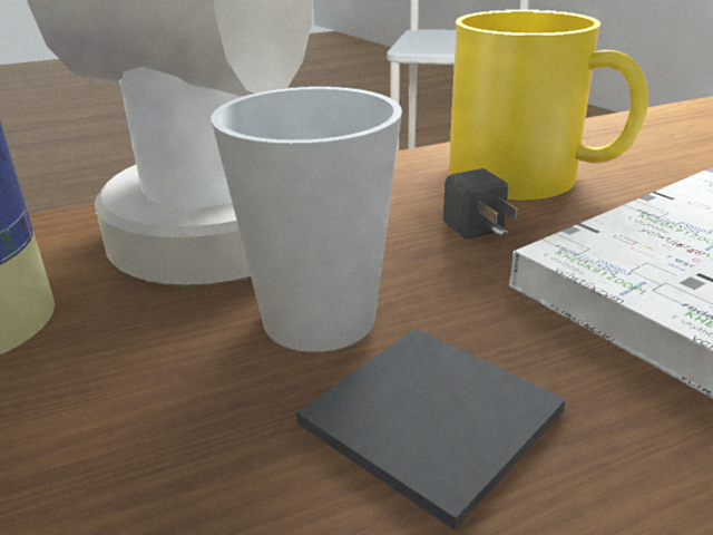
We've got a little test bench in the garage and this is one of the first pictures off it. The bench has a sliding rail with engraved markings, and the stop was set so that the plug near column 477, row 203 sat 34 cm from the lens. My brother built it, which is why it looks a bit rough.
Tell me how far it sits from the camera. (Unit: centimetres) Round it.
That's 34 cm.
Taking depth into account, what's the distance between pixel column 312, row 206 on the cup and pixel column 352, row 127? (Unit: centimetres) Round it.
It comes to 6 cm.
